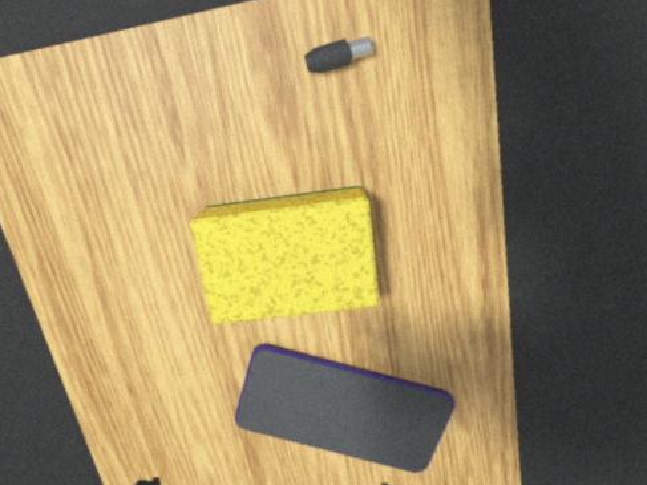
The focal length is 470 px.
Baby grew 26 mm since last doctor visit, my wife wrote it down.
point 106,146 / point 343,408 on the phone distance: 240 mm.
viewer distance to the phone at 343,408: 341 mm.
